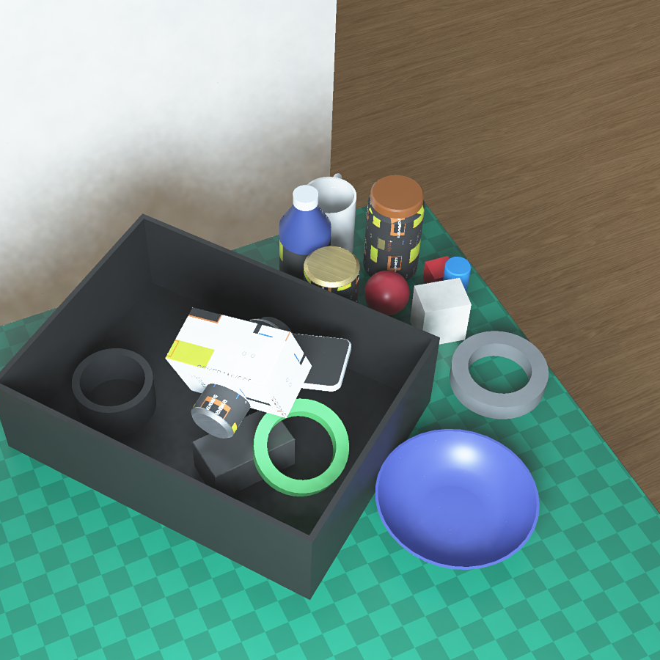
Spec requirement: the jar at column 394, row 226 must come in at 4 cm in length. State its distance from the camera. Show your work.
Actual size ≈ 12.0 cm
Edge pixels: (389, 269), (399, 175)
Size in pixels = √((399 - 389)² + (269 - 175)²) = 95 px
Focal length ≈ 1210 px
Distance from the camera = focal length × actual size / size in pixels = 1210 × 12.0 / 95 = 152.8 cm
